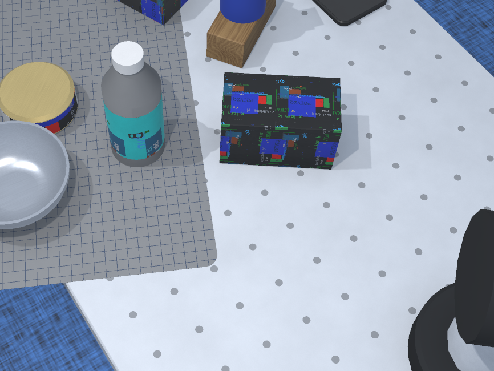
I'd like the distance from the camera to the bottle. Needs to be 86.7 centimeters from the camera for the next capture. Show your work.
Real span ≈ 5.8 cm
Opposite edges: (104, 108), (162, 99)
Apparent span = √((162 - 104)² + (108 - 99)²) = 59 px
Focal length ≈ 780 px
Depth = focal length × real span / apparent span = 780 × 5.8 / 59 = 76.7 cm
